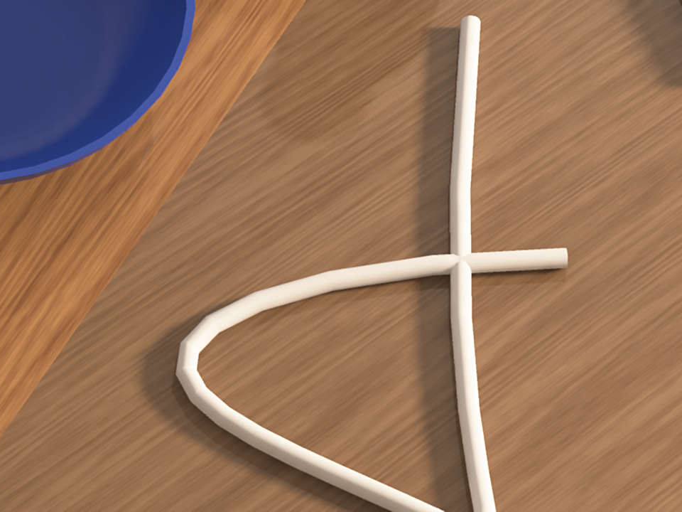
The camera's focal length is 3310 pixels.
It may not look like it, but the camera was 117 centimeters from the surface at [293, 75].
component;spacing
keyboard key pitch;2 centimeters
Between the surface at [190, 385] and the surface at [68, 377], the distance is 4 centimeters.
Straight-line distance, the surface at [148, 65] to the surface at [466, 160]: 11 centimeters.
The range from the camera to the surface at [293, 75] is 117 centimeters.
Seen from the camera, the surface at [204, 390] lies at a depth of 109 centimeters.
